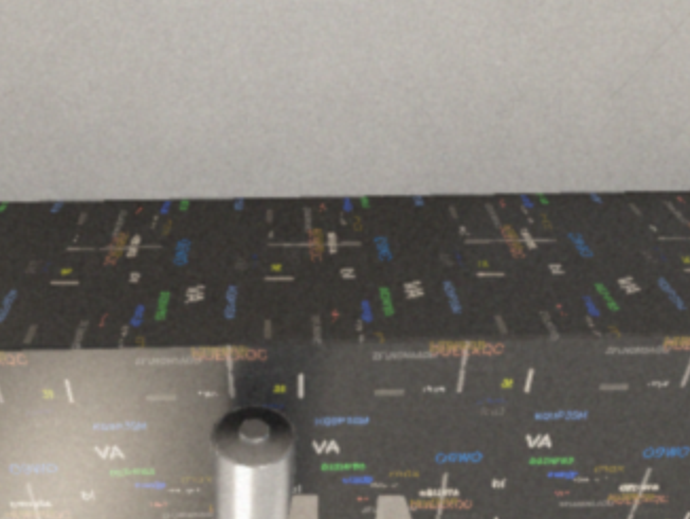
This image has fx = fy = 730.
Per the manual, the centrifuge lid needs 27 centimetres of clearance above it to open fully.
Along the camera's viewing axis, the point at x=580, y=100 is 20 centimetres out.
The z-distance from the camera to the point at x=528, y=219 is 19.9 centimetres.
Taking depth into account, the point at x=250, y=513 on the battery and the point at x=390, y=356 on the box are 4.5 centimetres apart.
